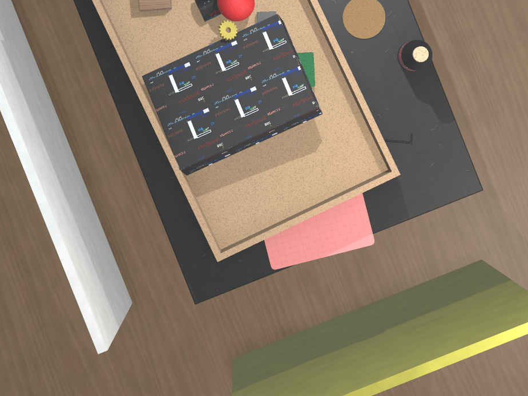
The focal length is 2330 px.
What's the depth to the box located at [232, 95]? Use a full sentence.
The distance between the lens and the box located at [232, 95] is 15.1 ft.
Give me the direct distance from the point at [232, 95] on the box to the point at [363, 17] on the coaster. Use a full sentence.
The 3D distance between the point at [232, 95] on the box and the point at [363, 17] on the coaster comes to 1.1 ft.
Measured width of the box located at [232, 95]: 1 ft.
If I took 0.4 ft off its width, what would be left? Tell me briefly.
Going by the figure you gave, it's 0.6 ft.
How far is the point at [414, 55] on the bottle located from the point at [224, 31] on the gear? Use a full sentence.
As the crow flies, the point at [414, 55] on the bottle to the point at [224, 31] on the gear is 1.3 ft.
